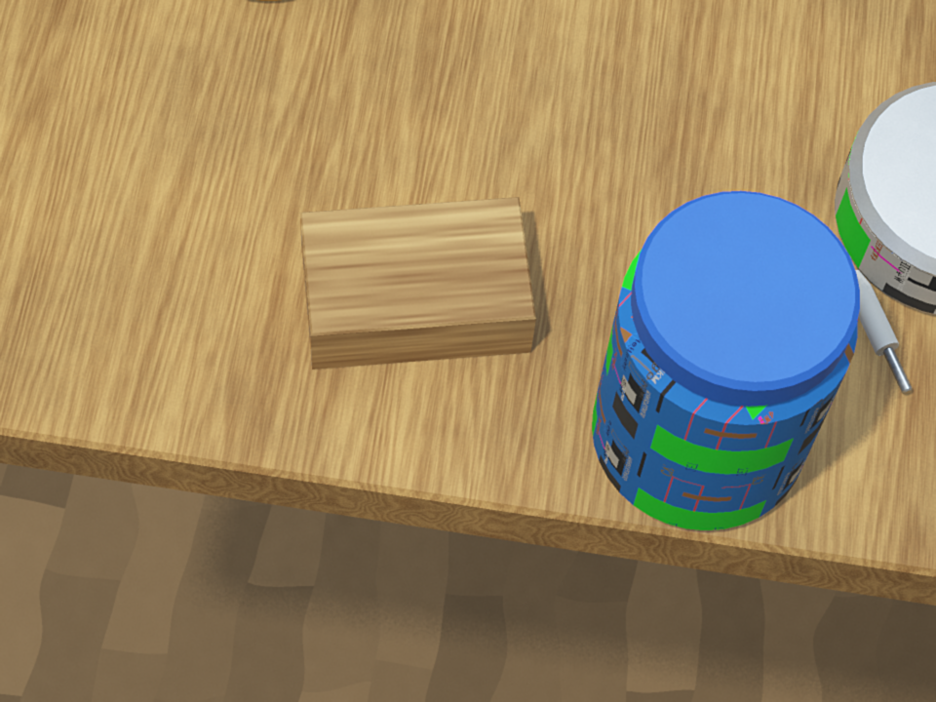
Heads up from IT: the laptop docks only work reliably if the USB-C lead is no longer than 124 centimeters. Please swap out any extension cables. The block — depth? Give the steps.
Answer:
Physical size ≈ 5.5 cm
Edge pixels: (412, 204), (424, 360)
Size in the image = √((424 - 412)² + (360 - 204)²) = 156 px
Focal length ≈ 2180 px
Distance from the camera = focal length · physical size / size in the image = 2180 · 5.5 / 156 = 76.9 cm
